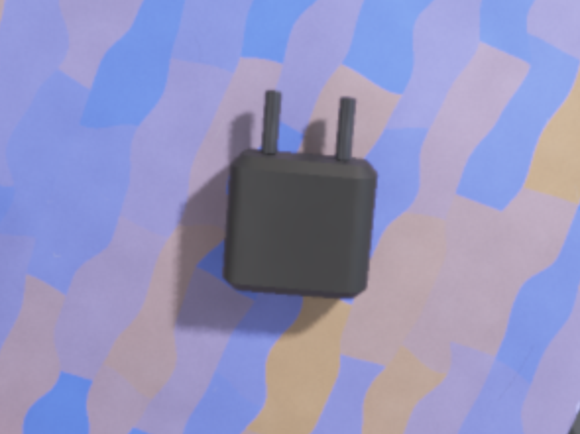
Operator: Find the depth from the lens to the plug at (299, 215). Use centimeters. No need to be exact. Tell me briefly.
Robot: About 21 centimeters.
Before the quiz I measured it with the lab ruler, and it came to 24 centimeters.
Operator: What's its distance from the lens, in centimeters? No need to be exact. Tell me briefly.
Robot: 24 centimeters.
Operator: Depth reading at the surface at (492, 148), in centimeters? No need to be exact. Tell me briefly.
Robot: The depth is 25 centimeters.
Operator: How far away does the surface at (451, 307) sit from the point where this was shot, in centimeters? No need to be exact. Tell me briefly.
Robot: The depth is 26 centimeters.
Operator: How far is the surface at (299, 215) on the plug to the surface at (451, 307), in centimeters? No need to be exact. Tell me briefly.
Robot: Straight line: 6 centimeters.
